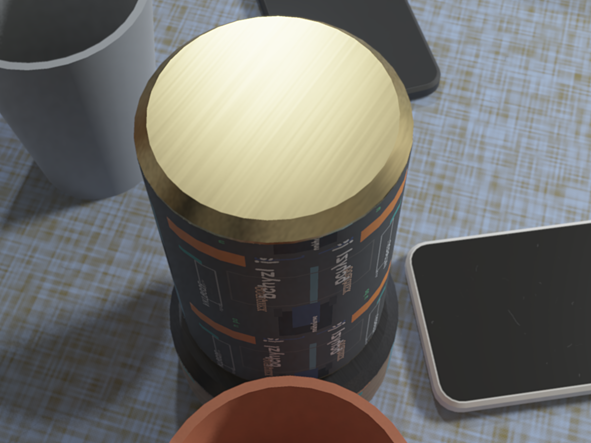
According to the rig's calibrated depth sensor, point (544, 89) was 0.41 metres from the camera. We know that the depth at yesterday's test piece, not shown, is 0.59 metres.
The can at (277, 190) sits 0.21 metres from the camera.
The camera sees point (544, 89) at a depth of 0.41 metres.
